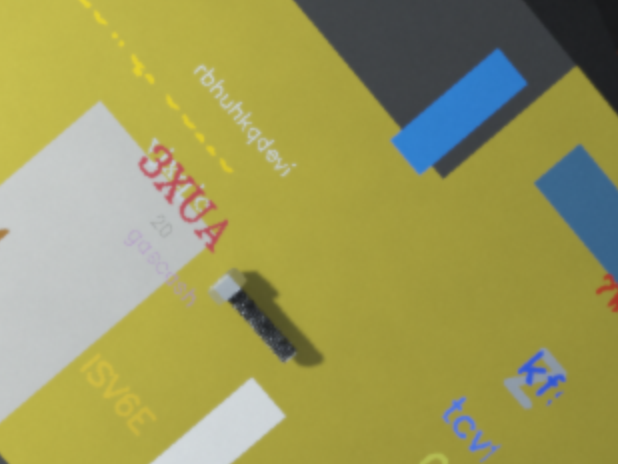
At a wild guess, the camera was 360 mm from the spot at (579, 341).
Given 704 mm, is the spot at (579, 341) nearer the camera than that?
yep
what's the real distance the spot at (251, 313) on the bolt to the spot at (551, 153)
about 162 mm
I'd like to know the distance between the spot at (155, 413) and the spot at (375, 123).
about 173 mm
